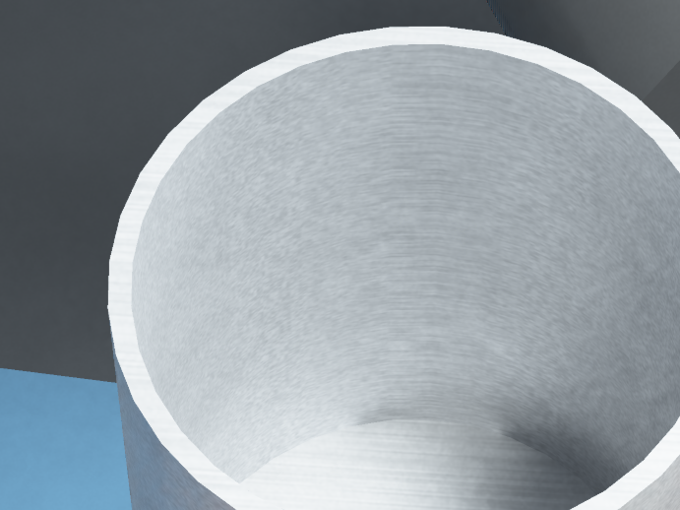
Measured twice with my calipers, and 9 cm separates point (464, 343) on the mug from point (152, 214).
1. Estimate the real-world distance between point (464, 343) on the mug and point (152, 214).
9 cm
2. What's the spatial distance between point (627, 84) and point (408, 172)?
12.6 cm
